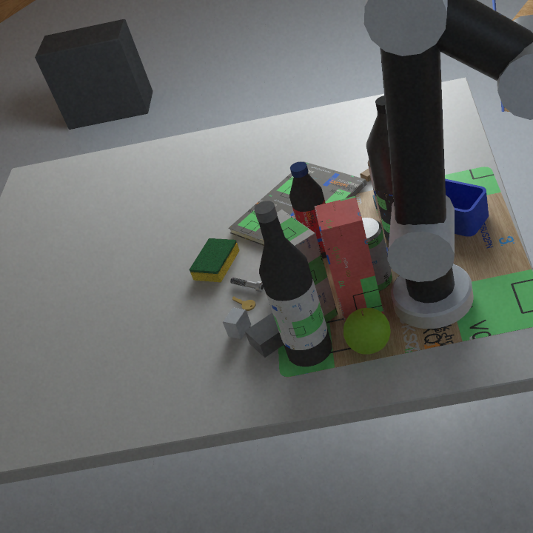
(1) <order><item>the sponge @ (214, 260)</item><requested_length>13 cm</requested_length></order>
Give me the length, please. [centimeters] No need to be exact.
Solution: 10 cm
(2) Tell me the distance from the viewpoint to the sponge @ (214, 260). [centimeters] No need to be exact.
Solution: 161 cm
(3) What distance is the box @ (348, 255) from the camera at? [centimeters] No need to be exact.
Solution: 134 cm
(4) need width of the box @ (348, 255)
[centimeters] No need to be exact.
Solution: 7 cm
